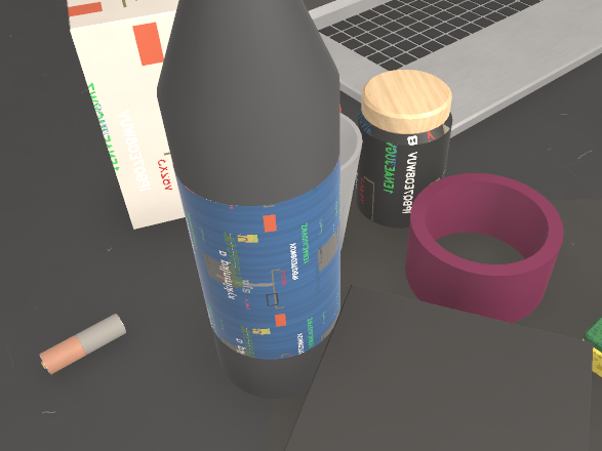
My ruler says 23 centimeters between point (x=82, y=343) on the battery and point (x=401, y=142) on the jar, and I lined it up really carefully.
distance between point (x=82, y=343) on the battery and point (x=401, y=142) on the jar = 23 centimeters
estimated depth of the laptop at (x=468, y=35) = 63.3 centimeters
